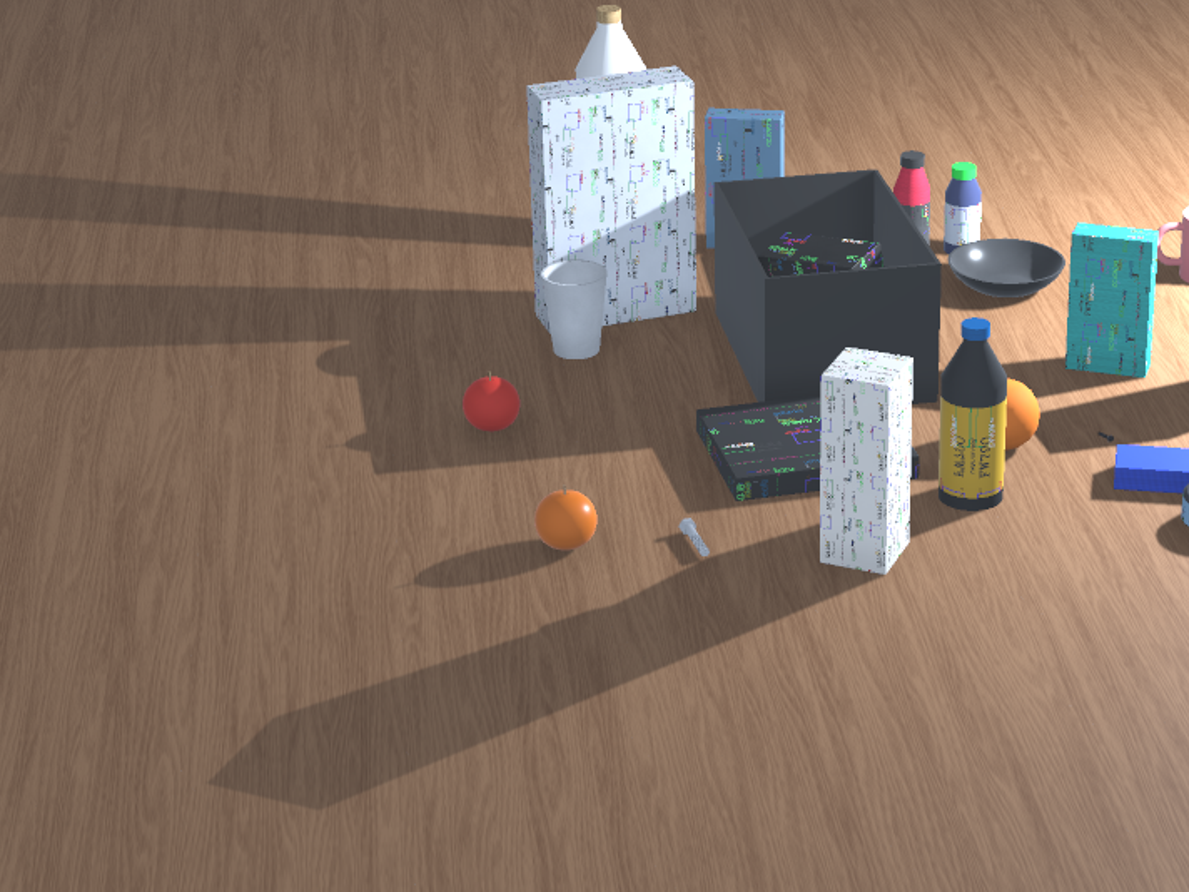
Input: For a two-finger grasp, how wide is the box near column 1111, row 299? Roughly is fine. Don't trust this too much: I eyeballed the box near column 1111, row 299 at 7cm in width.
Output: The physical width of the box near column 1111, row 299 comes out to 9cm.
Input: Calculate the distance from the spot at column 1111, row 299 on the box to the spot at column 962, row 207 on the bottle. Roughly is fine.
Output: Measured in 3D, the distance from the spot at column 1111, row 299 on the box to the spot at column 962, row 207 on the bottle is 38cm.
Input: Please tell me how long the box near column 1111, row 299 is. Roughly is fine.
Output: Along its longest axis, the box near column 1111, row 299 measures 18cm.
